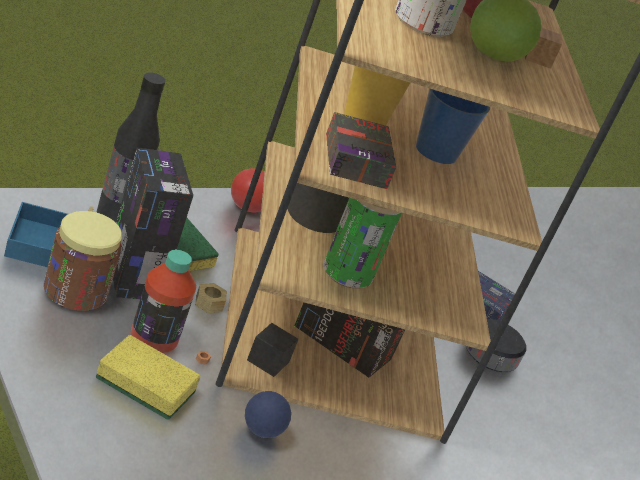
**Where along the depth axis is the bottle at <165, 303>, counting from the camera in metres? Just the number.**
1.48

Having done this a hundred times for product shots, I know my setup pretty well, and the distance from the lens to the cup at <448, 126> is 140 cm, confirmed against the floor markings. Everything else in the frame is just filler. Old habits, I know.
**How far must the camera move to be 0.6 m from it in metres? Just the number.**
0.8

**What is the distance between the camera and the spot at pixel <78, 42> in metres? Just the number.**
3.44

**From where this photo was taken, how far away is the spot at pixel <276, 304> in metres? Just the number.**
1.62

